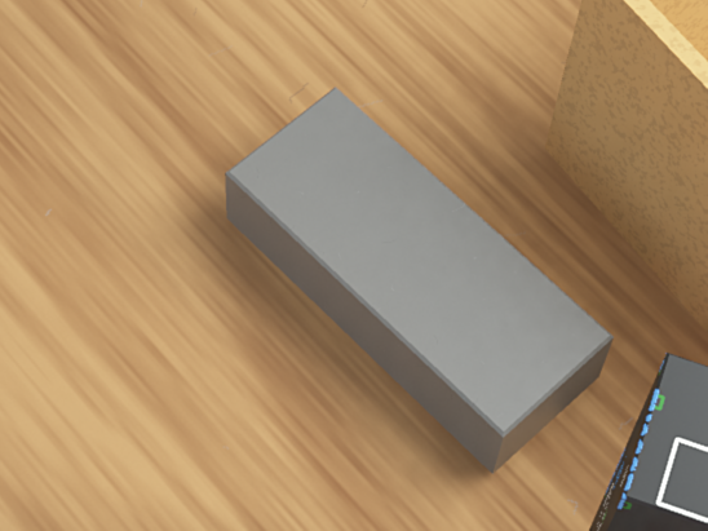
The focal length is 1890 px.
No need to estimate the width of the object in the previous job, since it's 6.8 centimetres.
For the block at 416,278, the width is 6.5 centimetres.
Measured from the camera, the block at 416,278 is 67.5 centimetres away.
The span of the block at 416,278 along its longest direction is 14.6 centimetres.
